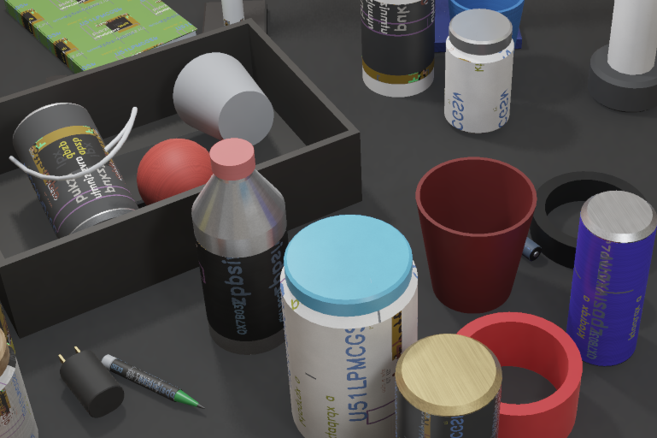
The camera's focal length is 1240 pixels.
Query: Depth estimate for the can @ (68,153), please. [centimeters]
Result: 98 cm
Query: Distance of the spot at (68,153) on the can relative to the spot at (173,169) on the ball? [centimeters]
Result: 8.1 cm
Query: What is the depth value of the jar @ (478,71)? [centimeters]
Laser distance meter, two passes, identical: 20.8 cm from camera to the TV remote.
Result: 108.6 cm
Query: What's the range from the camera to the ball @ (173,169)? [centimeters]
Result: 99.6 cm
